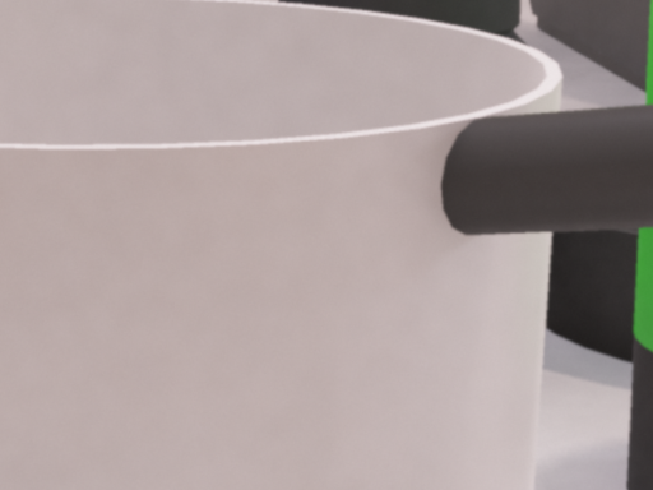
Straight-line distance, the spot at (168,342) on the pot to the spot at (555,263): 30cm.
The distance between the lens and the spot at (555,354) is 74cm.
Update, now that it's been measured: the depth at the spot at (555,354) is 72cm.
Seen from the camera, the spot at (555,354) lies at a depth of 72cm.
